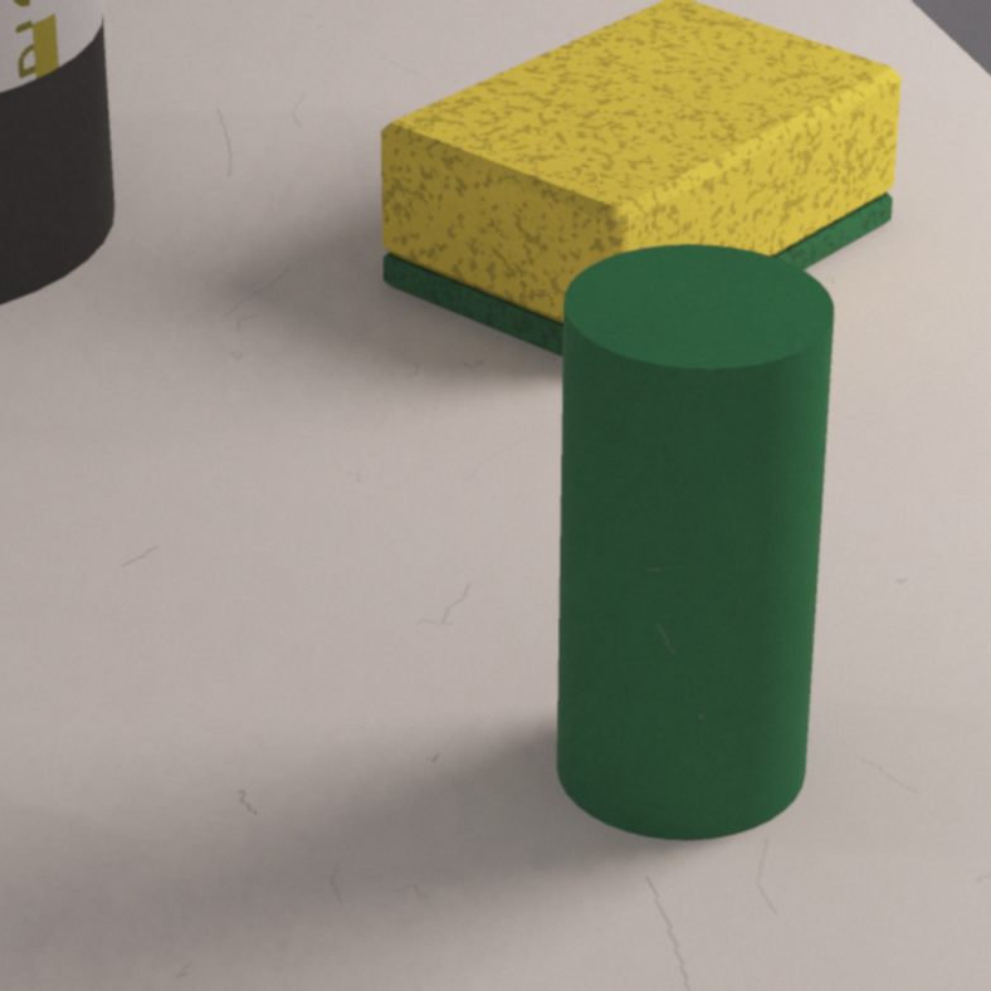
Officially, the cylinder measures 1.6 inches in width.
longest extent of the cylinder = 3.8 inches
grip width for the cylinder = 1.6 inches
